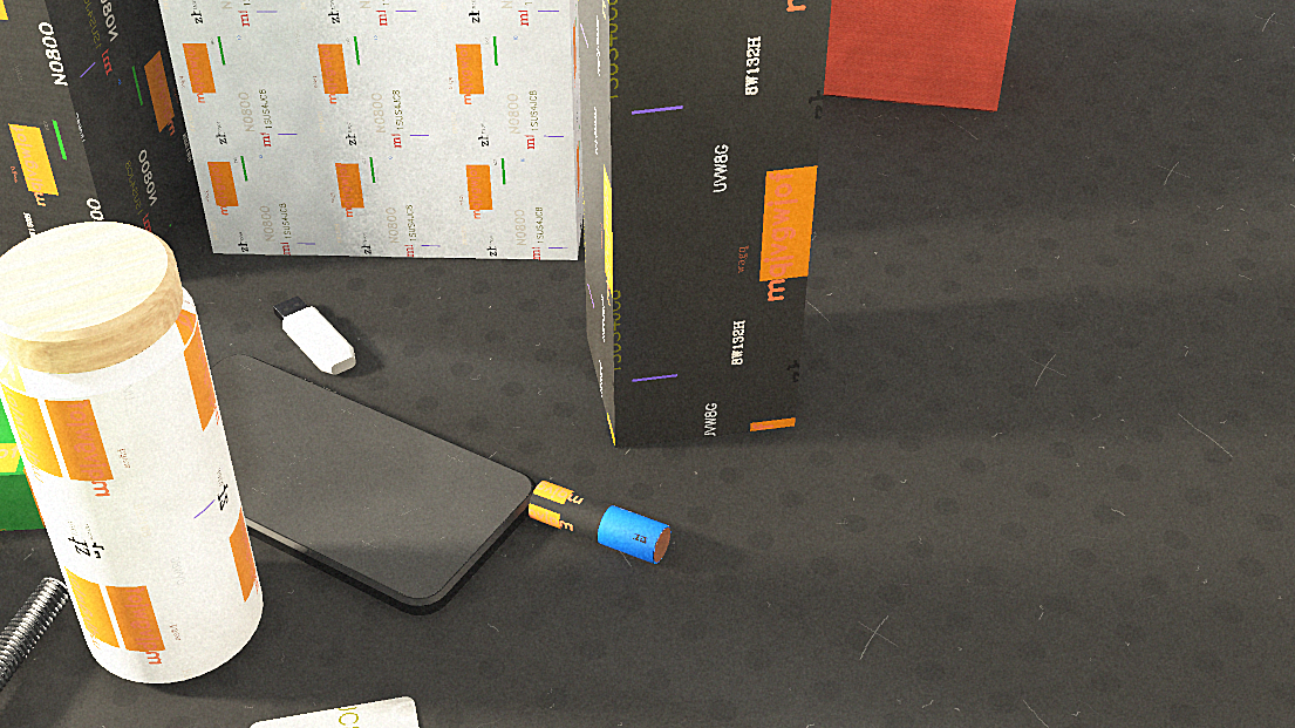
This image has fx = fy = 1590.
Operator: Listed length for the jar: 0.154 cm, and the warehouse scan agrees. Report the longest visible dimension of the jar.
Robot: Roughly 0.154 metres. The 0.154 cm figure must have the wrong number or unit.
